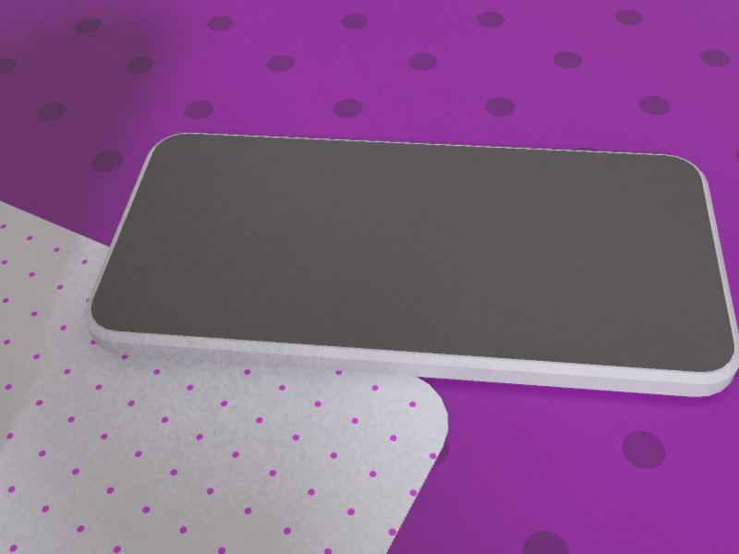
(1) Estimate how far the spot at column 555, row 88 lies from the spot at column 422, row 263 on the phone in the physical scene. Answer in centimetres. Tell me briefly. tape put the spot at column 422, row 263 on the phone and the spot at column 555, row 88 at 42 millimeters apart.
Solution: Straight line: 4.2 cm.
